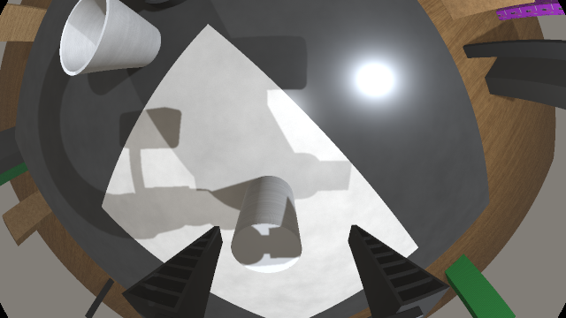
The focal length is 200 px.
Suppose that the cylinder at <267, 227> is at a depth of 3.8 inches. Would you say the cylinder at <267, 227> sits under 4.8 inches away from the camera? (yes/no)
Yes.
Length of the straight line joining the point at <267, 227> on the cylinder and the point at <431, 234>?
As the crow flies, the point at <267, 227> on the cylinder to the point at <431, 234> is 9 inches.
